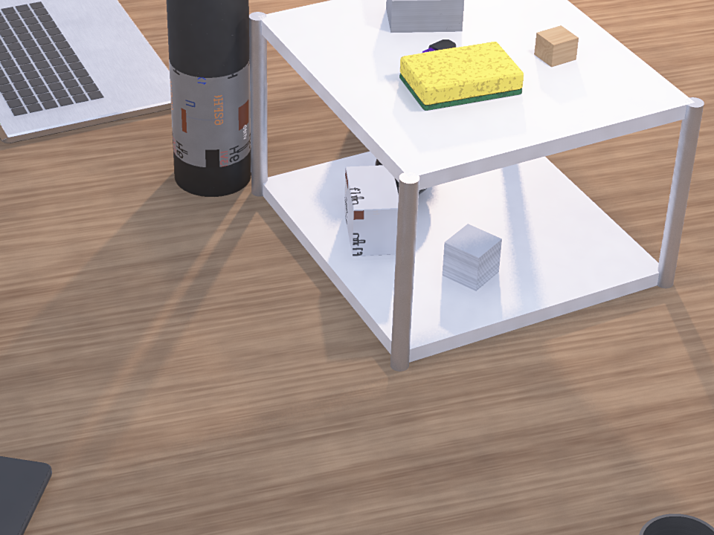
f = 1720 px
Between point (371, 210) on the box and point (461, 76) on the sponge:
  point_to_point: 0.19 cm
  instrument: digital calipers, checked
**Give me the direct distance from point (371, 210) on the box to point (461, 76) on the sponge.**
About 0.19 m, going by the photo. Is 0.19 cm a typo?

